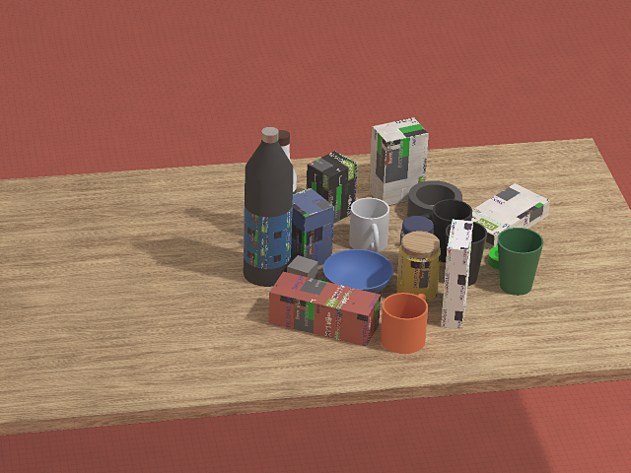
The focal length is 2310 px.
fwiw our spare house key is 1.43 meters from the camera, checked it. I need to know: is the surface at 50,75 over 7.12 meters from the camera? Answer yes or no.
No.
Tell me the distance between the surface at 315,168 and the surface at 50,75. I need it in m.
1.93 meters.
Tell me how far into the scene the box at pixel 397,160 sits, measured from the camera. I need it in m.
4.47 meters.
